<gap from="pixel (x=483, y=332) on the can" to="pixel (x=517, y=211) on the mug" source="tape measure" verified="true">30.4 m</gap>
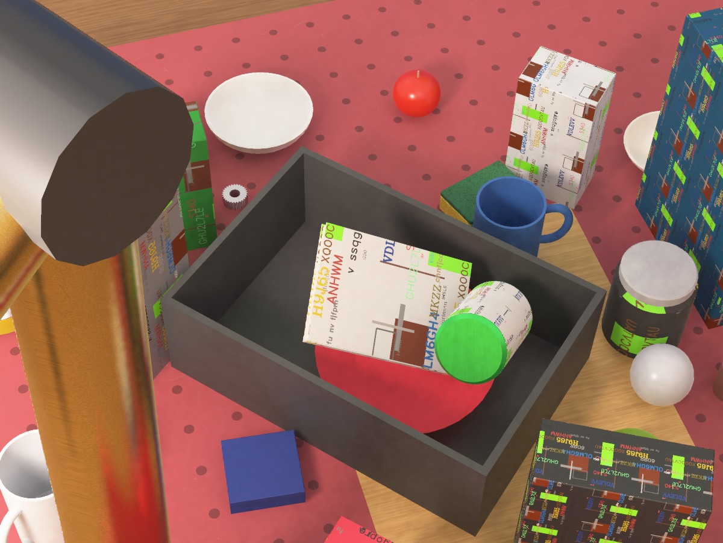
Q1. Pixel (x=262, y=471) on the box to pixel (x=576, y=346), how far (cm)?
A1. Roughly 34.5 centimeters.

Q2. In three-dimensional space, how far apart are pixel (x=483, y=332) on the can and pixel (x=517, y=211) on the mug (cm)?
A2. It looks closer to 30.4 centimeters, so I'd double-check that 30.4 m.

